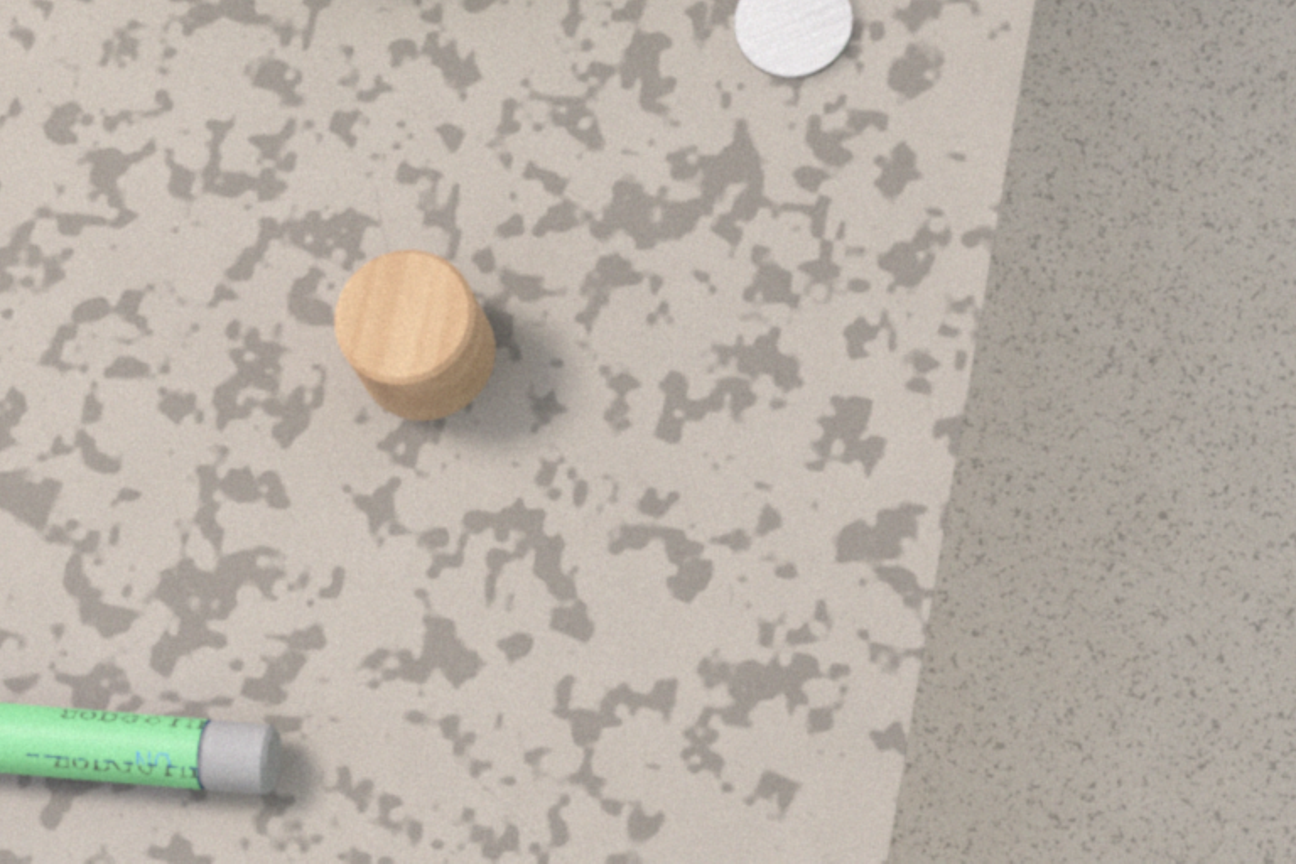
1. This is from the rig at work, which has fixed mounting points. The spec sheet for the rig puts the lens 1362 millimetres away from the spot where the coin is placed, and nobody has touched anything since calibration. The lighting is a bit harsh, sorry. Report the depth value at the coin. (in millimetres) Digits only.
1362
